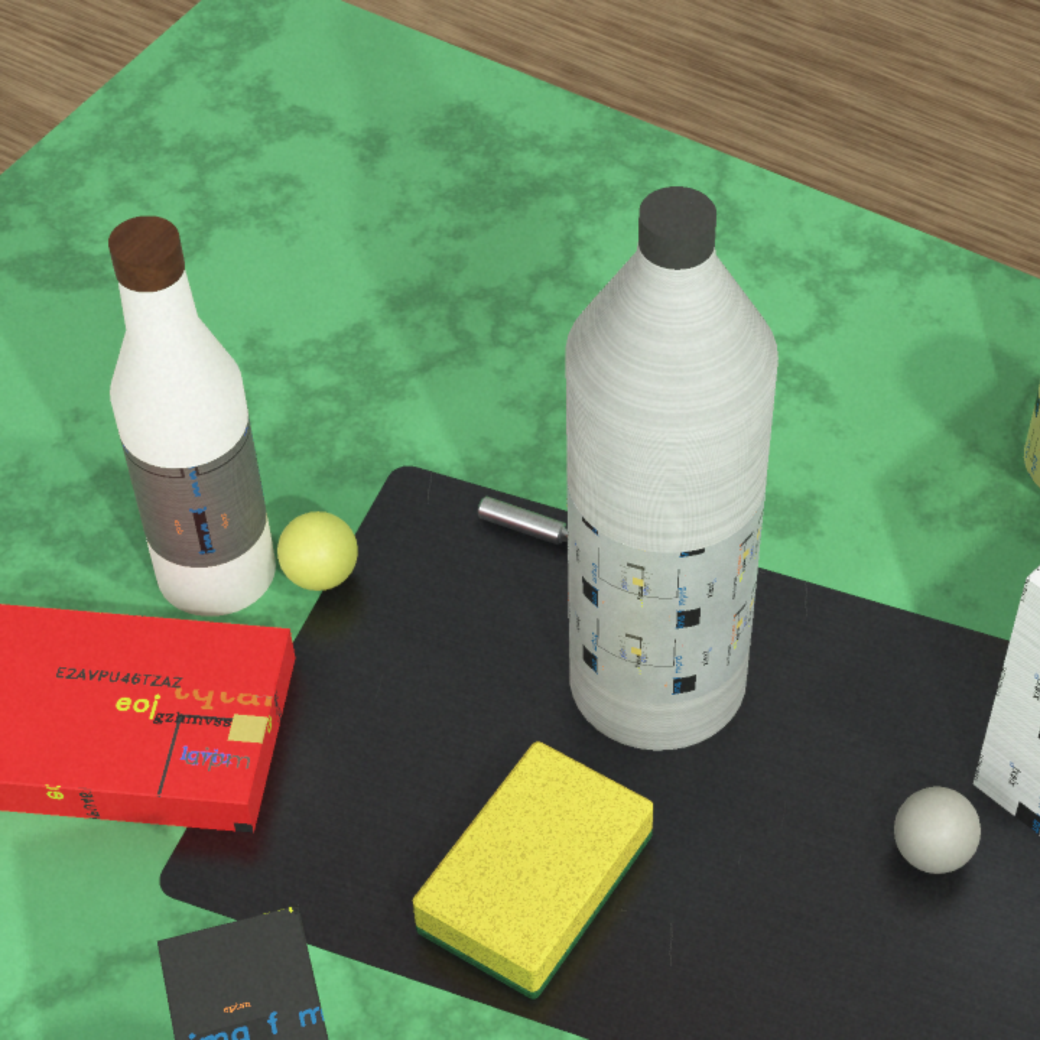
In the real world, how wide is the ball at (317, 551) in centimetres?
~3.9 cm
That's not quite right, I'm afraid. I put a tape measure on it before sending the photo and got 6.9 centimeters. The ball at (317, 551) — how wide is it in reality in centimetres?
6.9 cm
